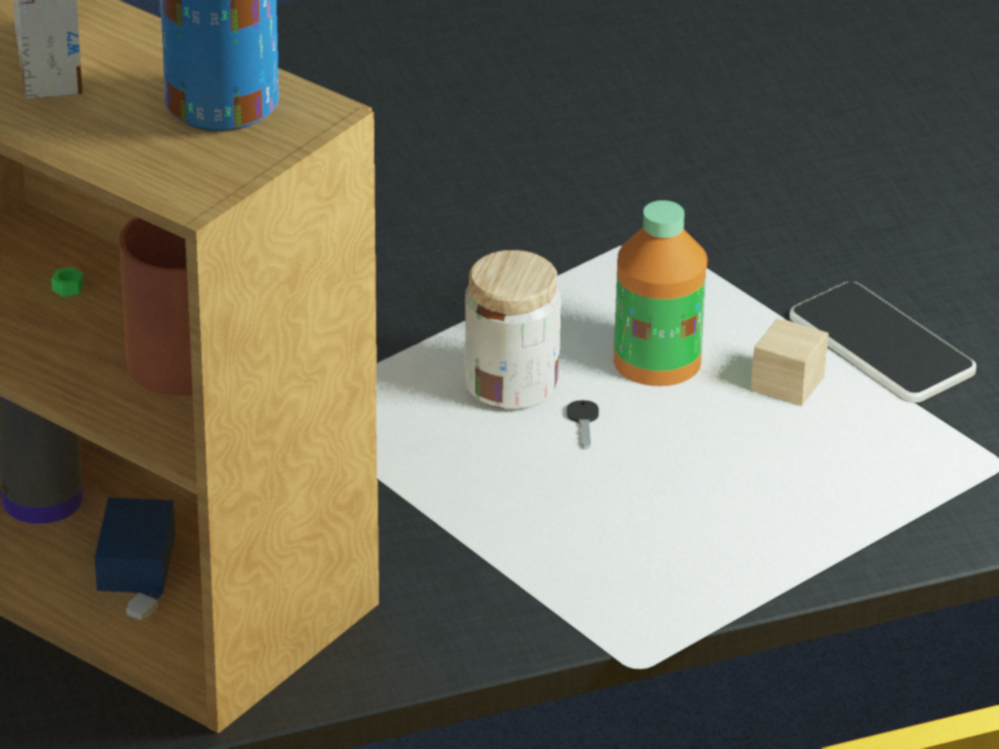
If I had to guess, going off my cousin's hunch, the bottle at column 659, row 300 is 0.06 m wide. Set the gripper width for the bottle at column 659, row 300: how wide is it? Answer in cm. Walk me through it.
Depth: about 294.0 cm
Opposite edges: (616, 292), (705, 295)
Span in the image = sqrt((705 - 616)^2 + (295 - 292)^2) = 89 px
Focal length: about 3900 px
Actual span = depth * span in the image / focal length = 294.0 * 89 / 3900 = 6.7 cm
